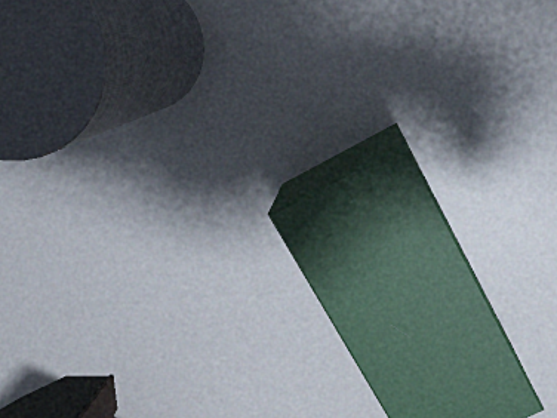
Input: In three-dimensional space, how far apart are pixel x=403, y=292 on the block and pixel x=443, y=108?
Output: 0.062m
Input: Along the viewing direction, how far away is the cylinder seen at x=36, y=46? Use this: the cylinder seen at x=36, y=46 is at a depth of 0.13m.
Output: 0.13m
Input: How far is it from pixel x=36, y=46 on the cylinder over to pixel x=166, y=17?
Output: 0.051m
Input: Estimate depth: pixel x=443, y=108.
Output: 0.206m
